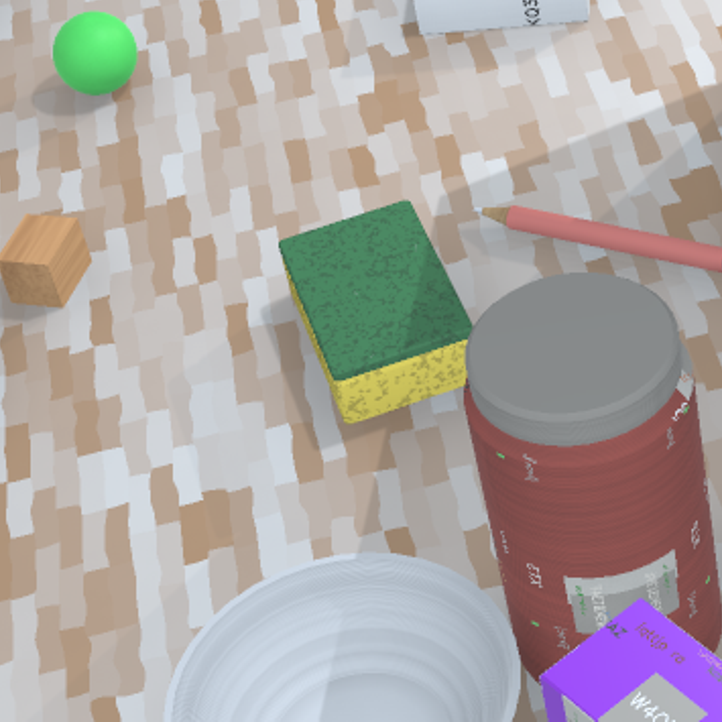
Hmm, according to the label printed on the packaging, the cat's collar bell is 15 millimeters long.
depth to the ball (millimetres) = 1146
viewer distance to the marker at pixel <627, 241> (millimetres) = 1016
